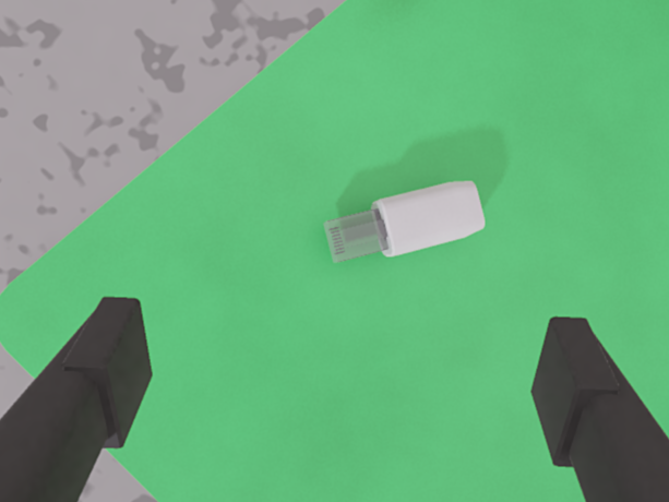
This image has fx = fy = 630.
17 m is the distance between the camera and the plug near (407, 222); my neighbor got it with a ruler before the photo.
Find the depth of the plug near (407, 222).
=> It looks closer to 17 cm, so I'd double-check that 17 m.
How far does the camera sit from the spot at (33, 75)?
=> ~17 cm
